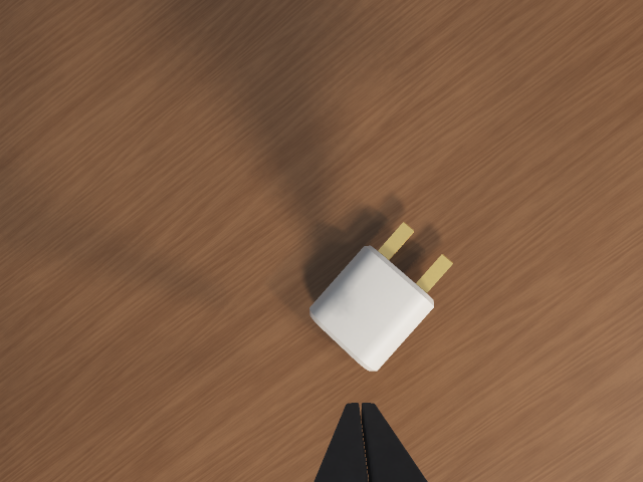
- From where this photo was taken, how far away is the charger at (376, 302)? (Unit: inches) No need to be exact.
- Looks like 8 inches.
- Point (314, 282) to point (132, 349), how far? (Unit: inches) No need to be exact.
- Close to 4 inches.
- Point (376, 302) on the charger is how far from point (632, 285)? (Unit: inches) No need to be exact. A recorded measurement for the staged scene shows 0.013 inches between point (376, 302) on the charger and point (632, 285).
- I think there's been a mix-up: it looks like 4 inches, not 0.013 inches.
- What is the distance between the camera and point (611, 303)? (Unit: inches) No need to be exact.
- Roughly 8 inches.
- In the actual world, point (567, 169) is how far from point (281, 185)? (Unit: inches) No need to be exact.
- Estimated: 5 inches.
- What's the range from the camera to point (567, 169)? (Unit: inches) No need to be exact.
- I'd say 8 inches.
